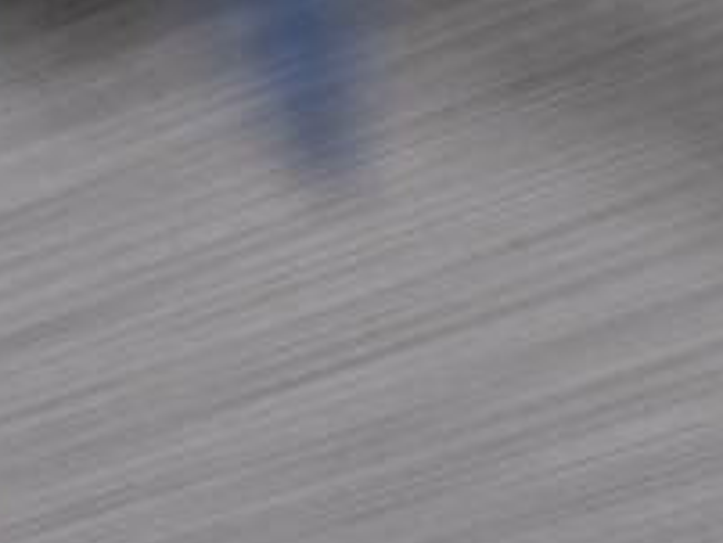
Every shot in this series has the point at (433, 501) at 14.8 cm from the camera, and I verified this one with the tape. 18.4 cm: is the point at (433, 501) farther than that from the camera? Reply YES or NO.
NO
